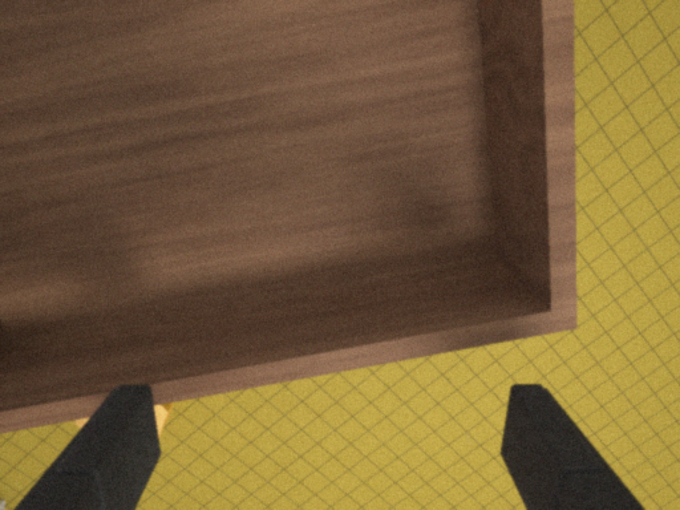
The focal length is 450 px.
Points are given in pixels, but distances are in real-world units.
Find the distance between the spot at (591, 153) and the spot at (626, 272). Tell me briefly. That's roughly 2.1 in.
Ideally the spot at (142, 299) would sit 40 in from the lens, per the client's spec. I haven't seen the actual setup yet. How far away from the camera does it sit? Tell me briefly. Depth: 7 in.
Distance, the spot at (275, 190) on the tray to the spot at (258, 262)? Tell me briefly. That's roughly 1.1 in.
